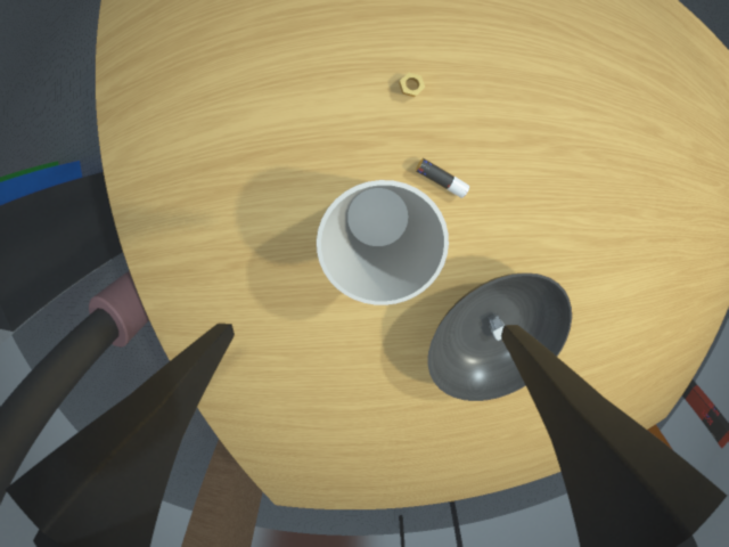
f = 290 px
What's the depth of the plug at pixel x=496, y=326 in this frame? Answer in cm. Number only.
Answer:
30.2
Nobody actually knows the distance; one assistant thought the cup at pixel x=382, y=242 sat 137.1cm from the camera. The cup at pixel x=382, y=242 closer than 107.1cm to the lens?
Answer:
Yes
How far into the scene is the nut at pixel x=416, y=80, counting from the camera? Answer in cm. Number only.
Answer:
20.7
